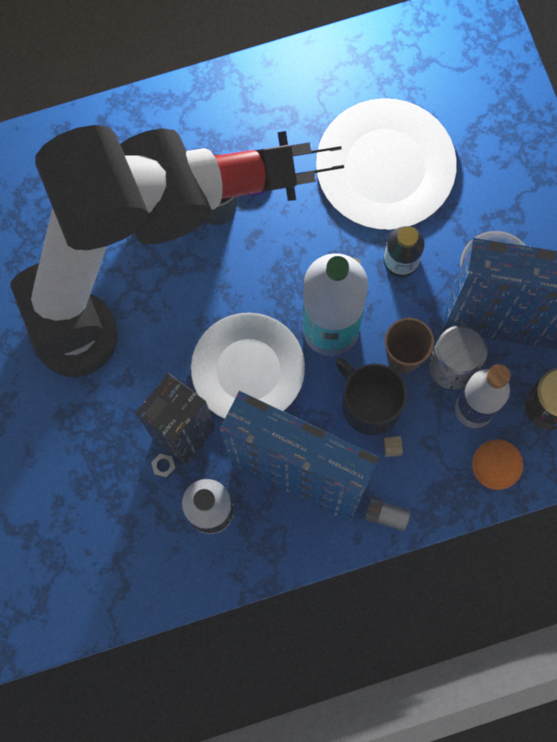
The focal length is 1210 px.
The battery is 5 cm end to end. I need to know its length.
5 cm
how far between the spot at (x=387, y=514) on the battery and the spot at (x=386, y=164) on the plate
47 cm
